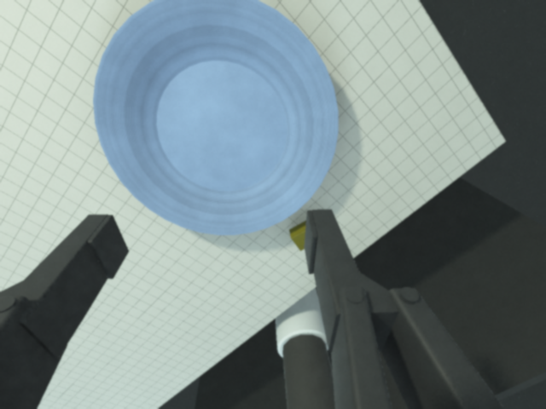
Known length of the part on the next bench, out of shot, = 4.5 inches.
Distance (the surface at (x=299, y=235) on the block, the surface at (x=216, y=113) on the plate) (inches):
6.9
